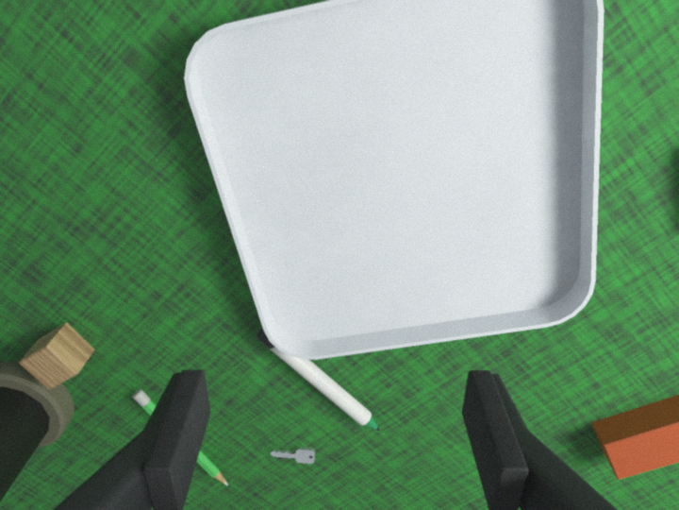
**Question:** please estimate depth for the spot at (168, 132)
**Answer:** Estimated at 14.2 in.

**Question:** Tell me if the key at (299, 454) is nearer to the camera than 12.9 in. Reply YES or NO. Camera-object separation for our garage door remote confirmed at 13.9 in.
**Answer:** NO

